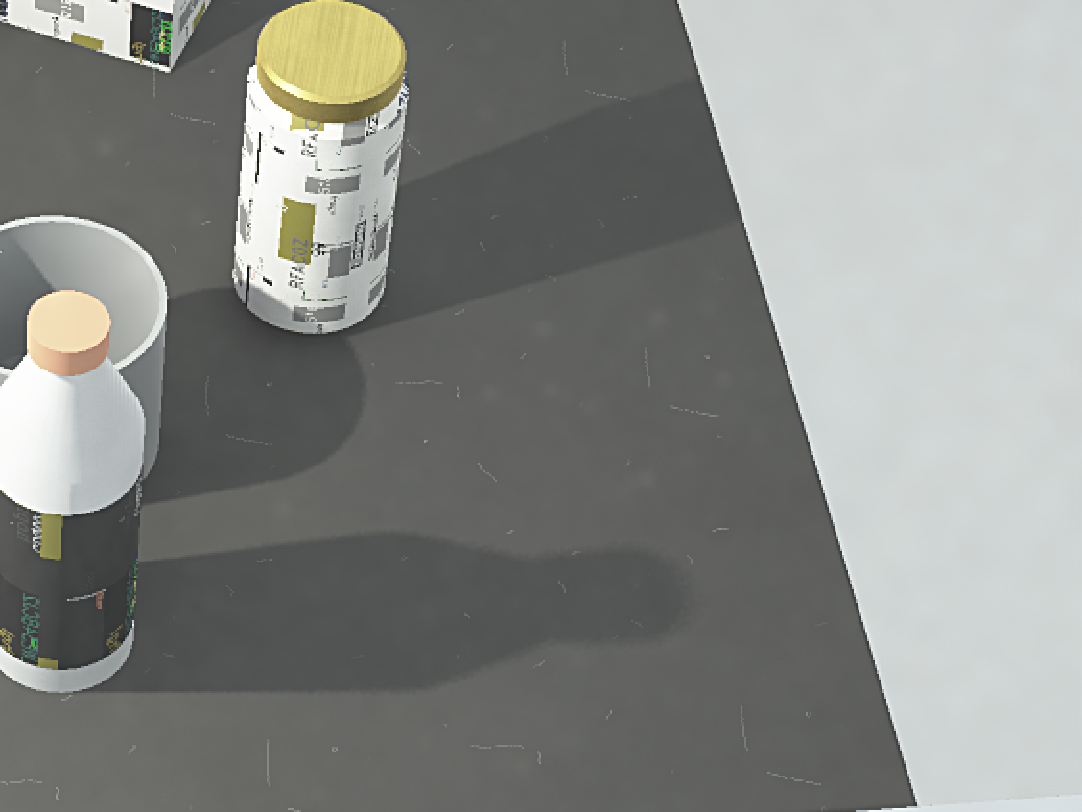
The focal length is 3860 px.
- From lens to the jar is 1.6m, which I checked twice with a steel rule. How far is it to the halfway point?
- It works out to 0.8m.
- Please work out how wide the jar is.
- 0.07m wide.
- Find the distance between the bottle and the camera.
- Depth: 1.46m.
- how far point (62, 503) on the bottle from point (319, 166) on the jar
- I get 0.22m.
